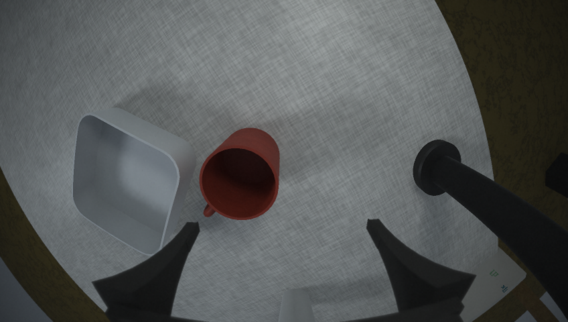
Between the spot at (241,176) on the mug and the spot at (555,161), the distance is 254.6 cm.
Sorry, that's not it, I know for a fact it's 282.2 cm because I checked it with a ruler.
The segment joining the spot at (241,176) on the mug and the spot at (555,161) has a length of 282.2 cm.
